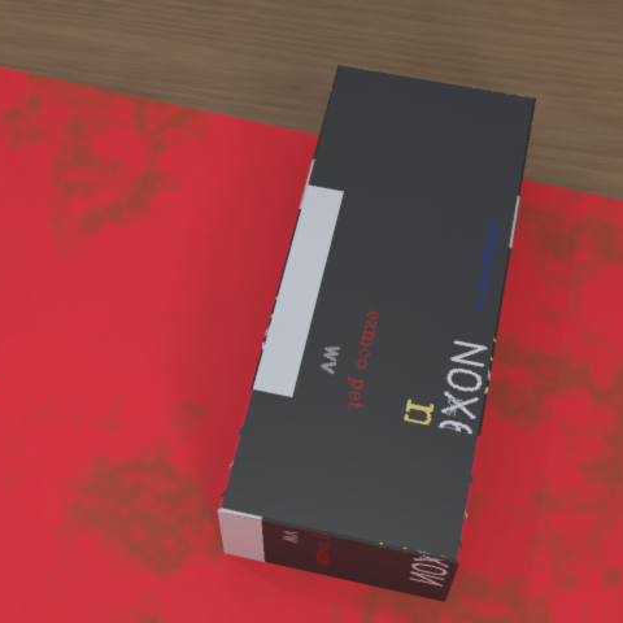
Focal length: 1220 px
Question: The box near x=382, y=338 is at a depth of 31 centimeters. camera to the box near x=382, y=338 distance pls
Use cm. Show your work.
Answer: Depth ≈ 31.0 cm (given)
Answer: 31.0 cm
